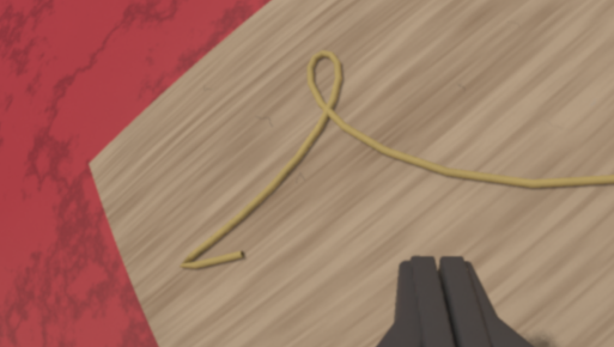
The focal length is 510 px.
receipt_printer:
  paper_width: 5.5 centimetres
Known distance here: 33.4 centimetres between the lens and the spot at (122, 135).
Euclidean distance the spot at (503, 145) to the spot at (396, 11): 10.2 centimetres
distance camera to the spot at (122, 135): 33.4 centimetres
